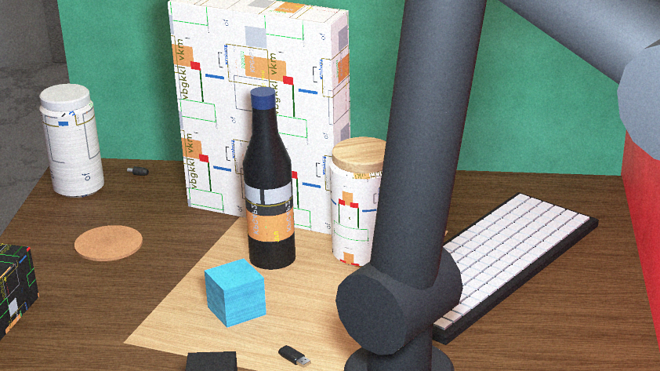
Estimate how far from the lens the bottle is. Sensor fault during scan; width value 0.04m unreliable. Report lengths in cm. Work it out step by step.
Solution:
Actual span ≈ 5.9 cm
Endpoints: (244, 179), (292, 176)
Apparent span = √((292 - 244)² + (179 - 176)²) = 48 px
Focal length ≈ 1180 px
Distance from the camera = focal length · actual span / apparent span = 1180 · 5.9 / 48 = 145.0 cm
